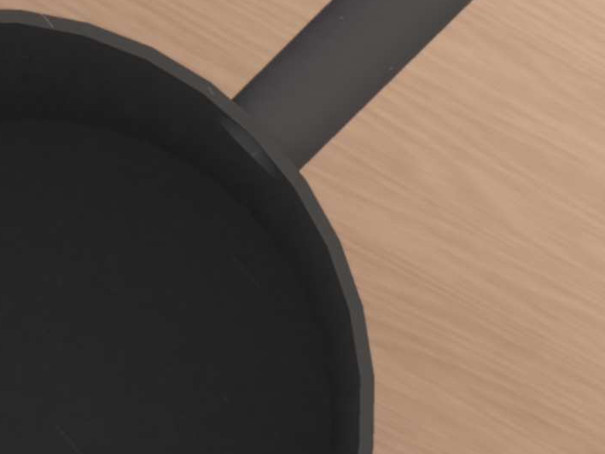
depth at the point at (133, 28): 18.4 in
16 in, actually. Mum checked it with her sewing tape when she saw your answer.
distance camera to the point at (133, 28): 16 in
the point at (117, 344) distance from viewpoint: 15.4 in
